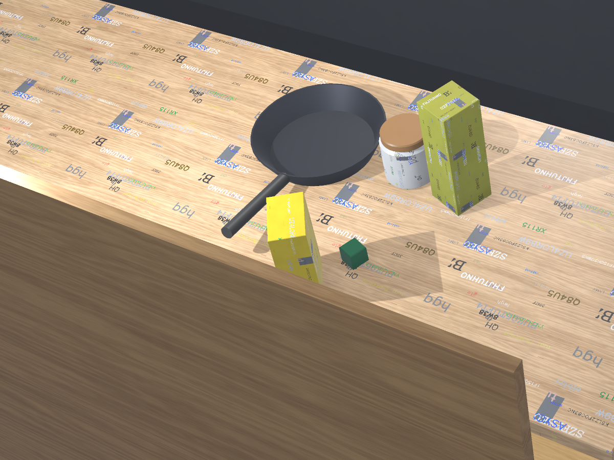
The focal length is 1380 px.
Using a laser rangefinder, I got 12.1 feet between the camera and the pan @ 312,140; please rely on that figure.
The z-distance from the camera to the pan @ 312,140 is 12.1 feet.
